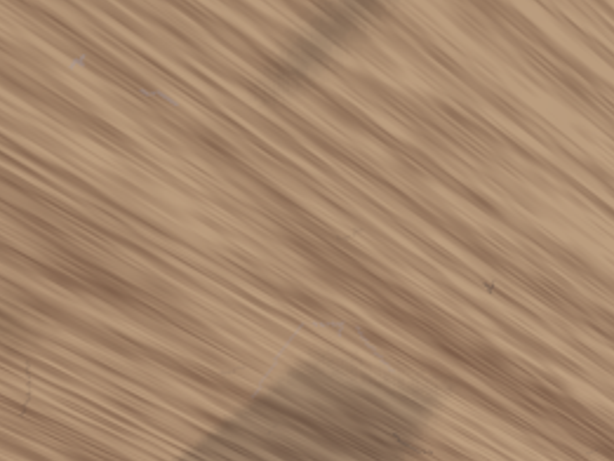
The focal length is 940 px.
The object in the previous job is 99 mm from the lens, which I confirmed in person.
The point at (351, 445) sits 197 mm from the camera.
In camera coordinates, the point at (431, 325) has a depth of 192 mm.
